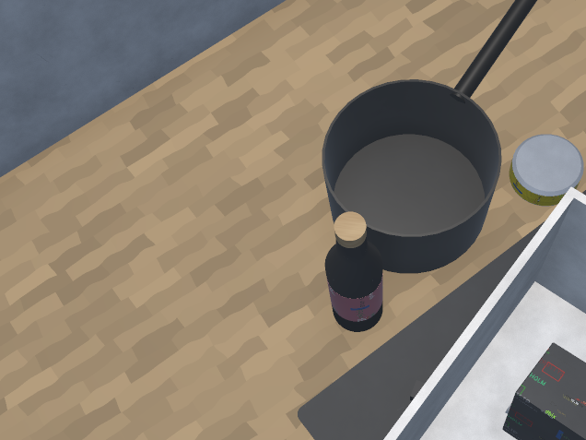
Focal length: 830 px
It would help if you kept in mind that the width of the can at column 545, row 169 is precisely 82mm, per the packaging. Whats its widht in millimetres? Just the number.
82
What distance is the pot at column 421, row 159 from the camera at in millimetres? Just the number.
1043
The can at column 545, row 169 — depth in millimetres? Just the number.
991
